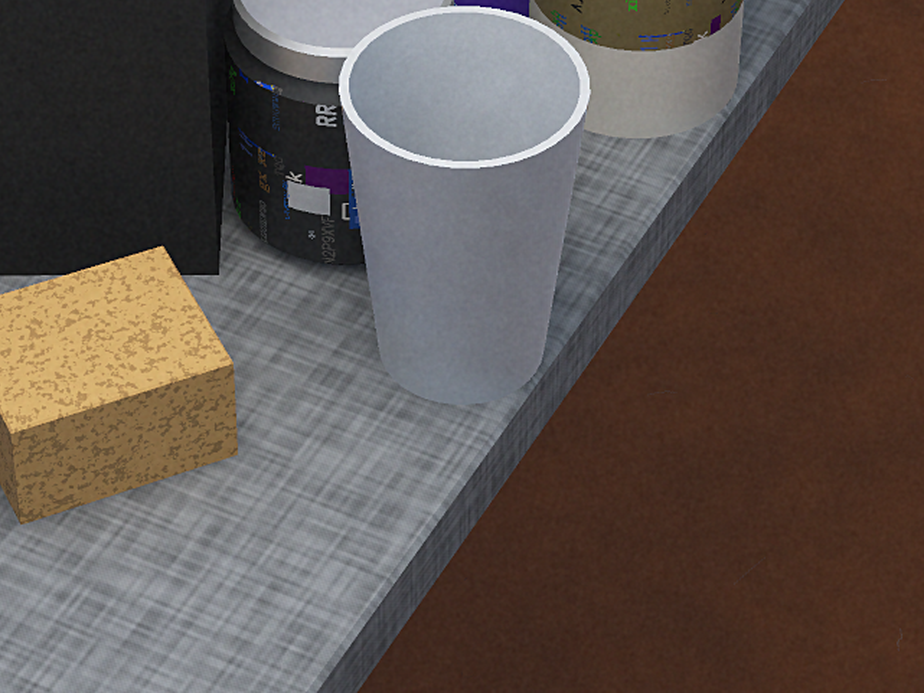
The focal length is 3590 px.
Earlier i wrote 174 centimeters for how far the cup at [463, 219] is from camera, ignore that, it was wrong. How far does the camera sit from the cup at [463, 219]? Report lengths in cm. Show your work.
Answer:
True span ≈ 12.8 cm
Endpoints: (410, 391), (478, 8)
Span in pixels = √((478 − 410)² + (391 − 8)²) = 389 px
Distance = focal length × true span / span in pixels = 3590 × 12.8 / 389 = 118.1 cm
